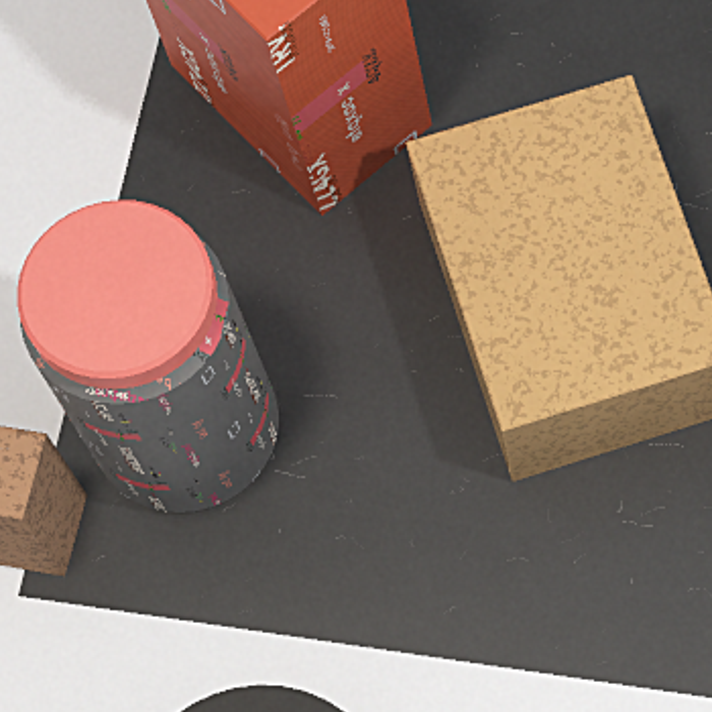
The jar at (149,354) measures 7.7 centimetres across.
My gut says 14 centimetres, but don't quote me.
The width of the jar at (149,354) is 7.7 centimetres.
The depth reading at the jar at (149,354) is 100.7 centimetres.
